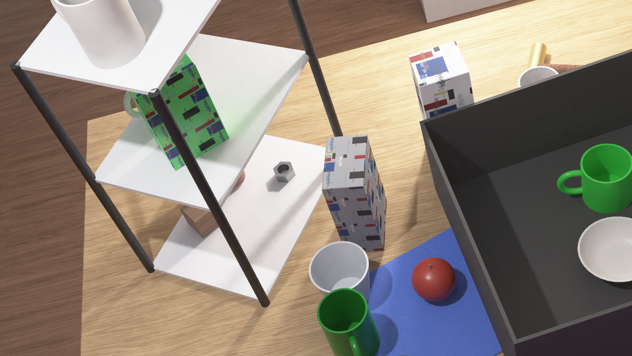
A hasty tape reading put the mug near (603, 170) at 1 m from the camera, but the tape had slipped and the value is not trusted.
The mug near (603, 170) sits 1.54 m from the camera.
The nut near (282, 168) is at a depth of 1.7 m.
